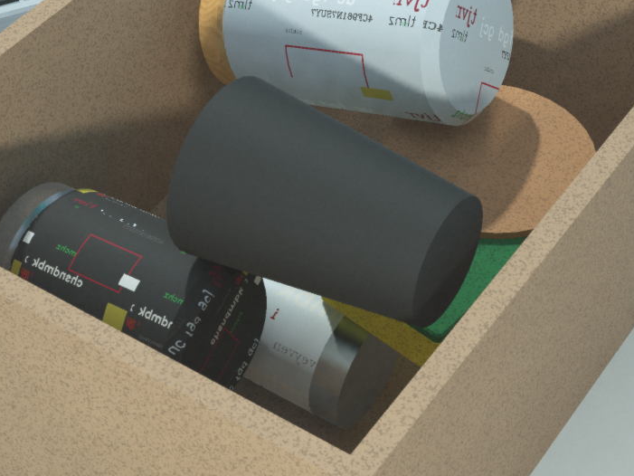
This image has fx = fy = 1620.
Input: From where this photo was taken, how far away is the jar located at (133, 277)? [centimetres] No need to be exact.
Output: 68
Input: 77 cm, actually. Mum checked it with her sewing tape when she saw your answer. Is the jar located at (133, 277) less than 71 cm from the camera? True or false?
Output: false
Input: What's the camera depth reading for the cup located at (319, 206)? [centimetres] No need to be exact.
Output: 70
